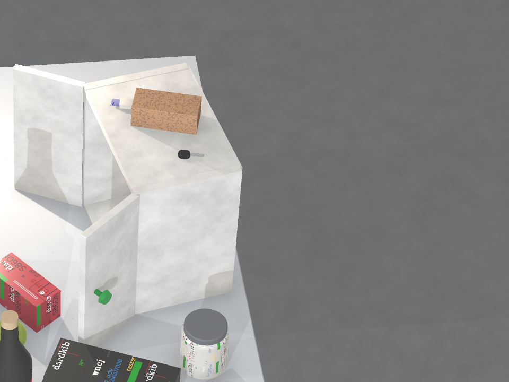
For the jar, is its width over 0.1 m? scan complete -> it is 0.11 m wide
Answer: yes
